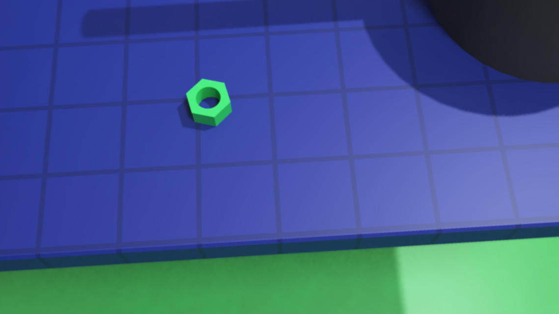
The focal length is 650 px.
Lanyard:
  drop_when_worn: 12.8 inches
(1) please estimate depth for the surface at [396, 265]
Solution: 43.5 inches
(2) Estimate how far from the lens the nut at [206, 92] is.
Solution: 17 inches
